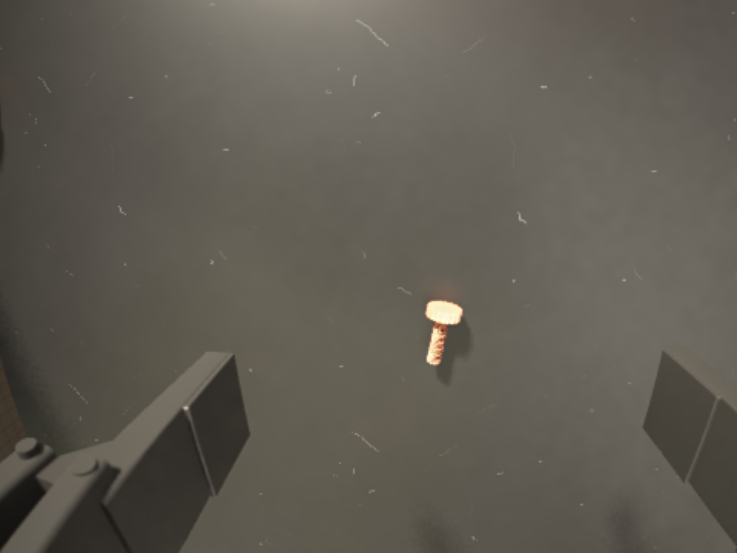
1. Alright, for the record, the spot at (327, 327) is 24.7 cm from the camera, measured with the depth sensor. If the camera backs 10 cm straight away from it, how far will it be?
34.7 cm.
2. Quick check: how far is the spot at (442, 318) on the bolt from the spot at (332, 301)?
6.5 cm.
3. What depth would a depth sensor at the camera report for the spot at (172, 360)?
26.8 cm.
